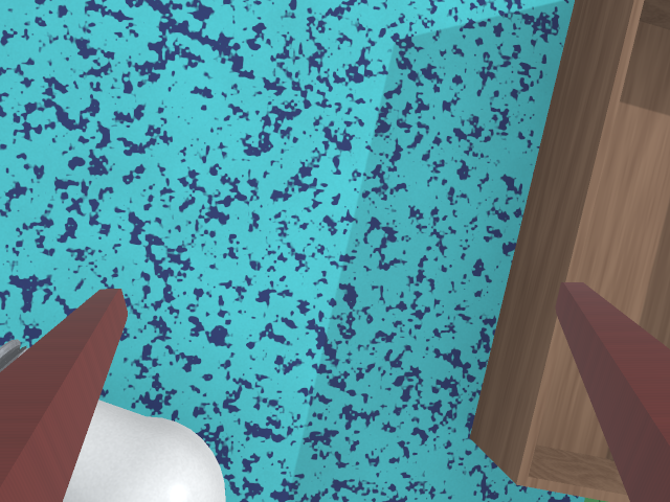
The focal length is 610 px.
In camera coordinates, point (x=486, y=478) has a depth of 8 inches.
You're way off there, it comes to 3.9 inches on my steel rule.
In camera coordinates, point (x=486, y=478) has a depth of 3.9 inches.
